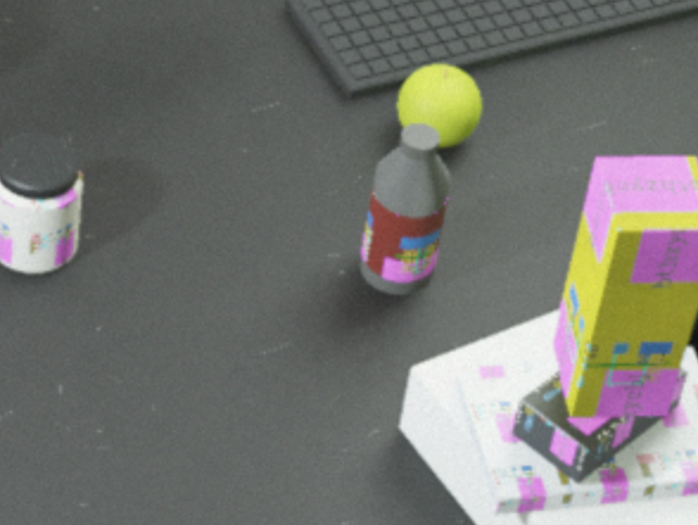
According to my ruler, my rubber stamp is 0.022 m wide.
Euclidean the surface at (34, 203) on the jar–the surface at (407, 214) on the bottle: 0.3 m
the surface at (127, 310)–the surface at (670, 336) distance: 0.5 m
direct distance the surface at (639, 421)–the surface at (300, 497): 0.3 m
